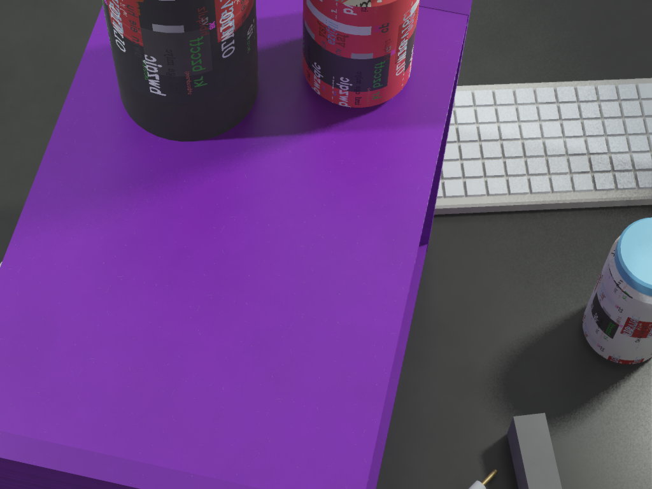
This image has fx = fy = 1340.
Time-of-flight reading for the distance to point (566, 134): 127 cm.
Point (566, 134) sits 127 cm from the camera.
